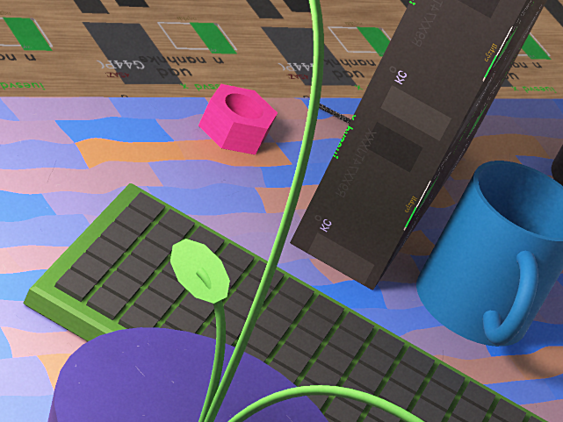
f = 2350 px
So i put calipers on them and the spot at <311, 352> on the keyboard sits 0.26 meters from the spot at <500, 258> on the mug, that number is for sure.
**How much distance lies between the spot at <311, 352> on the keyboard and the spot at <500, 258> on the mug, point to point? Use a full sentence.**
The spot at <311, 352> on the keyboard and the spot at <500, 258> on the mug are 0.26 meters apart.

